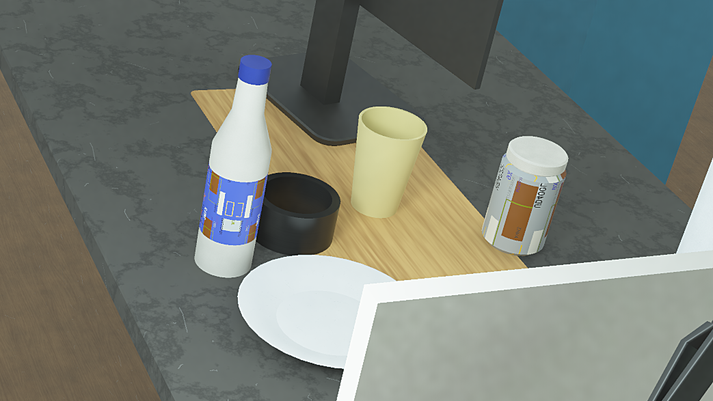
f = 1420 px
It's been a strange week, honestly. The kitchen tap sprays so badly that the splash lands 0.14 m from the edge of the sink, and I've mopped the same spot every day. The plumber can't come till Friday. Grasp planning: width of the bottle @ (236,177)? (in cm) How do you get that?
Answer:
Depth ≈ 140.0 cm
Opposite edges: (209, 161), (268, 171)
Size in pixels = √((268 - 209)² + (171 - 161)²) = 60 px
Physical size = depth × size in pixels / focal length = 140.0 × 60 / 1420 = 5.9 cm
